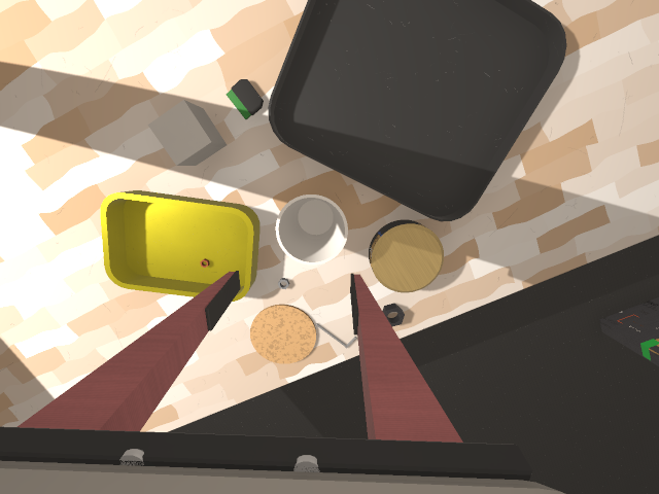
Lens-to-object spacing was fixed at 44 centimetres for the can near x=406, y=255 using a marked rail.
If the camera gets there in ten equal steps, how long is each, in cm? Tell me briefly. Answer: That would be 4.4 centimetres.
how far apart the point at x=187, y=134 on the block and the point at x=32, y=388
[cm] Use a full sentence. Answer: A straight line from the point at x=187, y=134 on the block to the point at x=32, y=388 would be 60.7 centimetres long.
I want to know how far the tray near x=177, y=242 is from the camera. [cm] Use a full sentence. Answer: Relative to the camera, the tray near x=177, y=242 sits at a depth of 47.9 centimetres.
